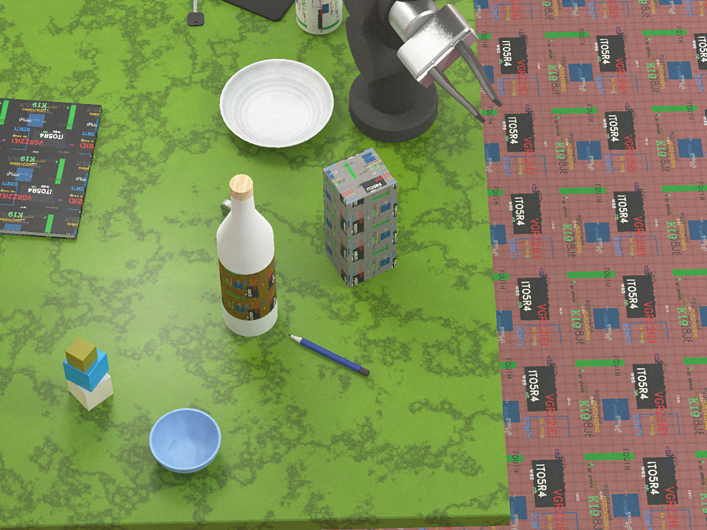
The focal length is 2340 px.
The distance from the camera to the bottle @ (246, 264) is 3.1 metres.
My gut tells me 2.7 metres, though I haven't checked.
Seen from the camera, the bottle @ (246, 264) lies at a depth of 3.1 metres.
